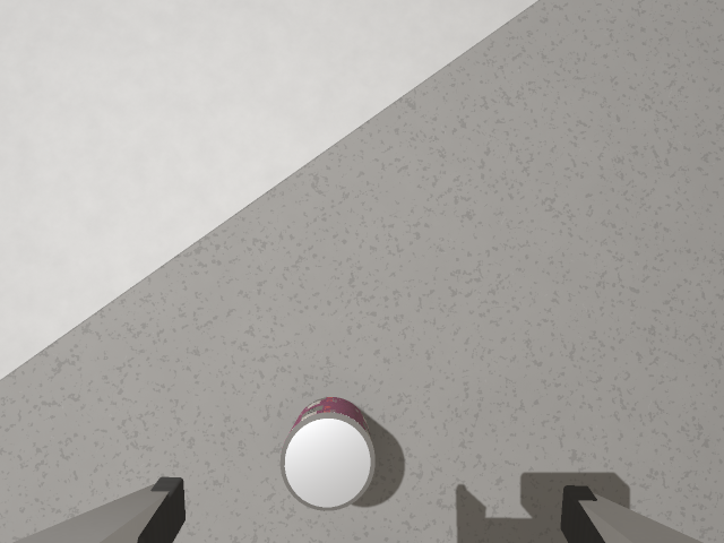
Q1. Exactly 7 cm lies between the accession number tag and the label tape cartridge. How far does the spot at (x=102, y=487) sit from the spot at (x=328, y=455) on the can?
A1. Roughly 25.1 cm.

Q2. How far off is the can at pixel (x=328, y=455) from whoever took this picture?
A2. Roughly 39.1 cm.

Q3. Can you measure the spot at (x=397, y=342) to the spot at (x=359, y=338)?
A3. Roughly 3.9 cm.

